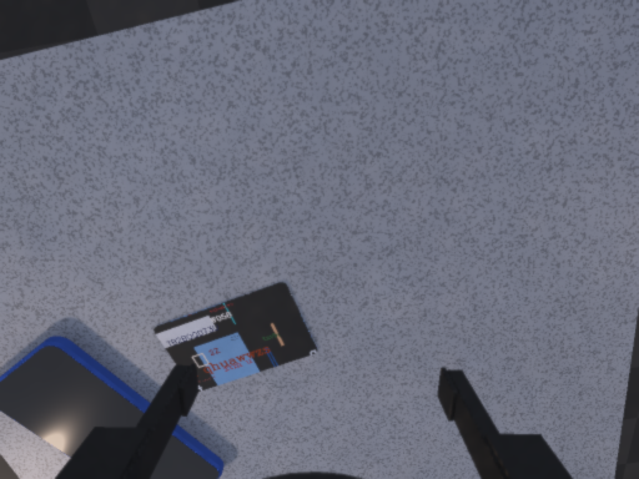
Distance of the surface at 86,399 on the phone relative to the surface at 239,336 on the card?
10.5 cm
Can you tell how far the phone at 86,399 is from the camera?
22.4 cm
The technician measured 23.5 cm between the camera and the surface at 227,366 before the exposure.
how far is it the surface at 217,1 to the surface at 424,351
22.5 cm
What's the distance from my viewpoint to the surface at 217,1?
16.1 cm
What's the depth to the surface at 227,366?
23.5 cm
